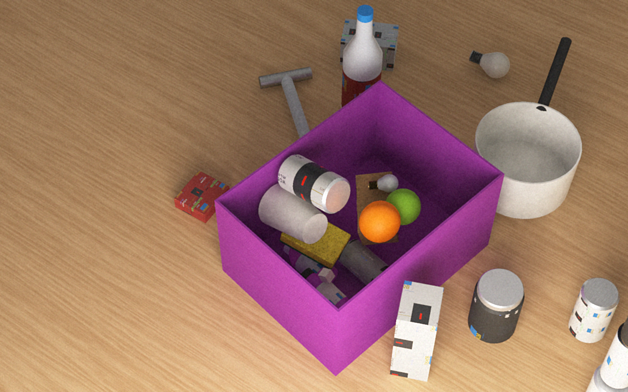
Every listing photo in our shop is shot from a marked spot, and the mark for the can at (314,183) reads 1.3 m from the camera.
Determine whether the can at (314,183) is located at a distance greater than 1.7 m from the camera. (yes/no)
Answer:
no
